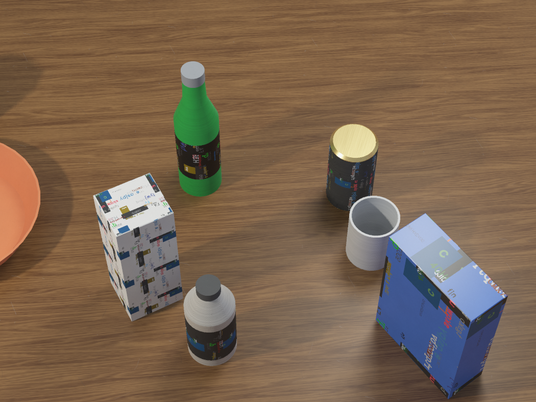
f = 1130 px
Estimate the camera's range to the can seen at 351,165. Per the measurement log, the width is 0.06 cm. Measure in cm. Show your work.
0.06 cm can't be right, so I'll go by the picture.
Physical size ≈ 6.5 cm
Edges: (327, 164), (375, 170)
Size in pixels = sqrt((375 - 327)^2 + (170 - 164)^2) = 48 px
Depth = focal length * physical size / size in pixels = 1130 * 6.5 / 48 = 153.0 cm
